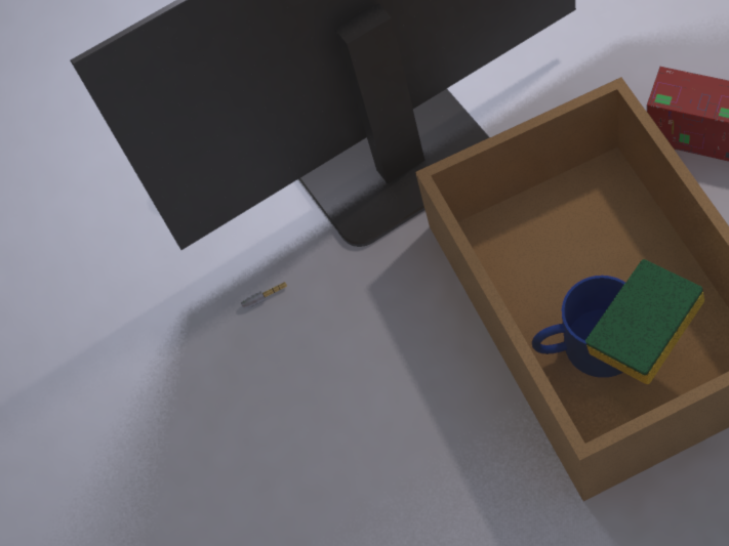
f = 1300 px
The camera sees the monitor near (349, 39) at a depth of 1.34 m.
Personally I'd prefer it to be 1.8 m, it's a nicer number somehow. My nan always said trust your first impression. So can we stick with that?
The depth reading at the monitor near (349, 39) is 1.34 m.
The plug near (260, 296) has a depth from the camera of 1.52 m.
